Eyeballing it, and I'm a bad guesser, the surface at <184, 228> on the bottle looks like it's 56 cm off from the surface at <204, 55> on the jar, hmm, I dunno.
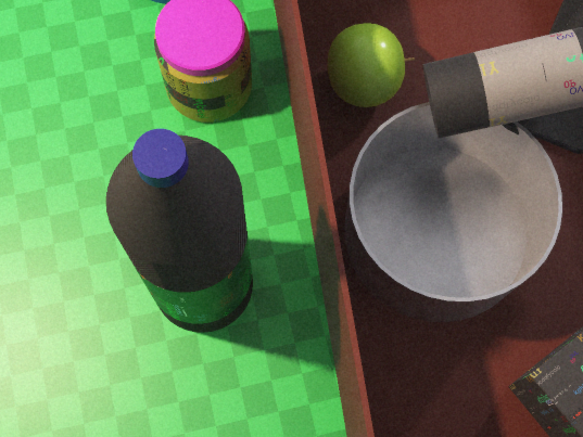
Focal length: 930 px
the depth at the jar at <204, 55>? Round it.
77 cm.
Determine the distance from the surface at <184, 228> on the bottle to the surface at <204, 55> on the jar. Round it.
25 cm.
